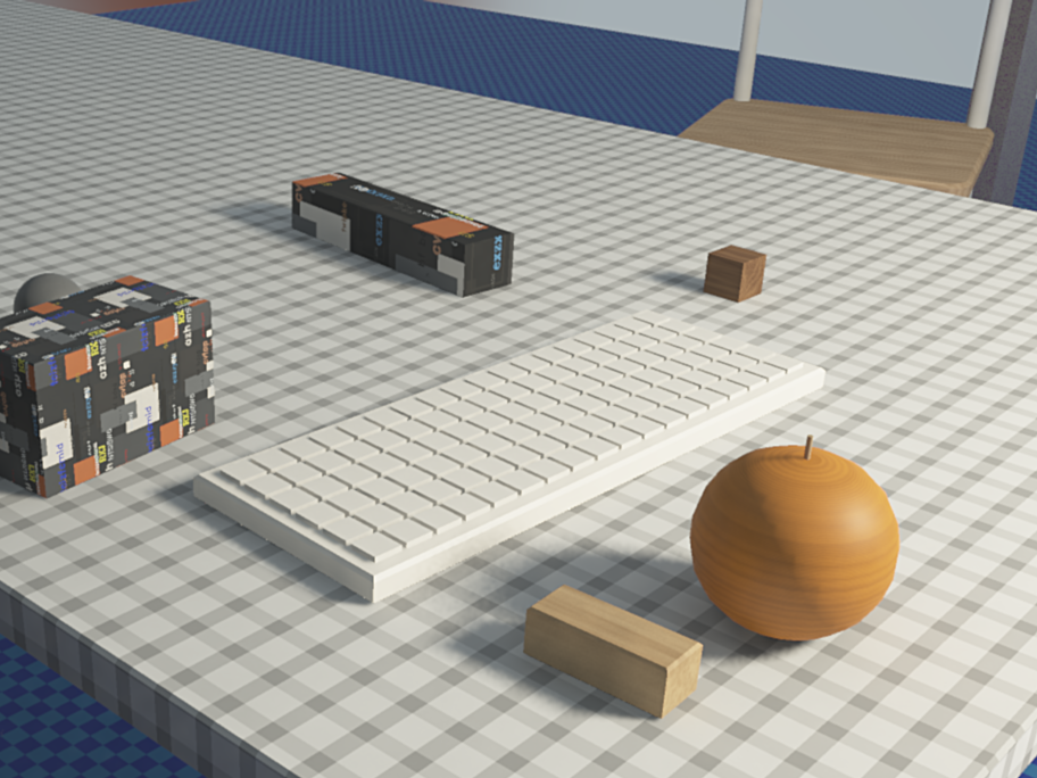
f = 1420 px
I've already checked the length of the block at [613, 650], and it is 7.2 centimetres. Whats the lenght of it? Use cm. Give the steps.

Actual size = 7.2 cm (from the question)
No estimate is needed, so the answer is 7.2 cm.
